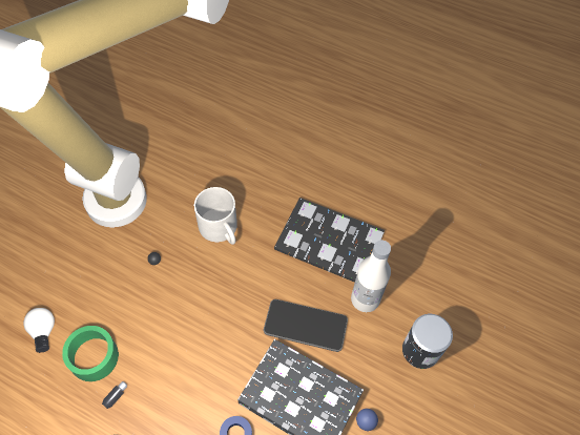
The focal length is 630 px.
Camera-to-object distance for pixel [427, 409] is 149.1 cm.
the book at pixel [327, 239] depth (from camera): 169.5 cm
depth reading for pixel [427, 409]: 149.1 cm
